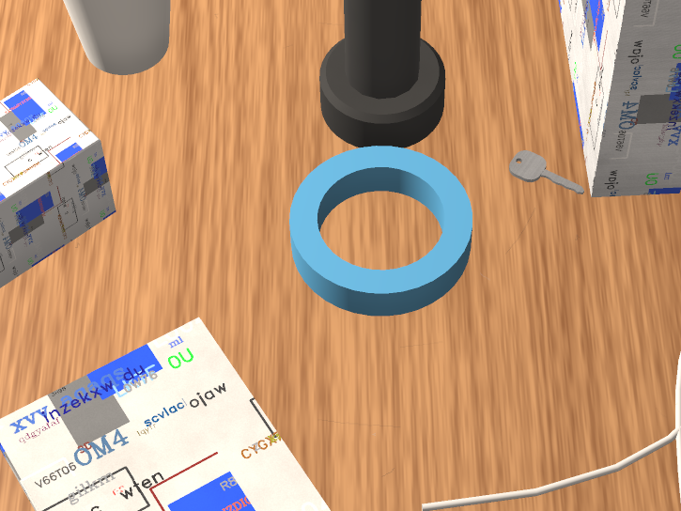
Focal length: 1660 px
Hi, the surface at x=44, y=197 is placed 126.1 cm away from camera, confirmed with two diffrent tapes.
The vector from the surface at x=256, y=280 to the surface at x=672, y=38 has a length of 36.7 cm.
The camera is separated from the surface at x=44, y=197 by 126.1 cm.
